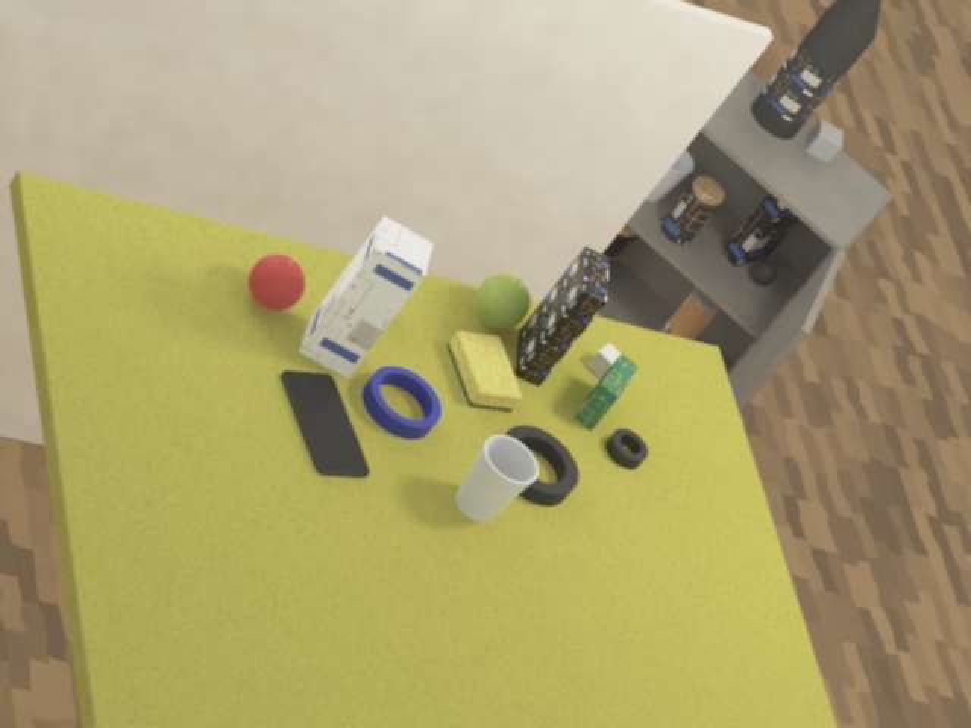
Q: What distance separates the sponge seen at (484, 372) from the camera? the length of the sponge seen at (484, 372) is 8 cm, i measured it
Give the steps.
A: Real size: about 8.0 cm, as given
Edge pixels: (470, 333), (498, 410)
Size in the image = sqrt((498 - 470)^2 + (410 - 333)^2) = 82 px
Focal length: about 3310 px
Distance from the camera = focal length * real size / size in the image = 3310 * 8.0 / 82 = 322.9 cm
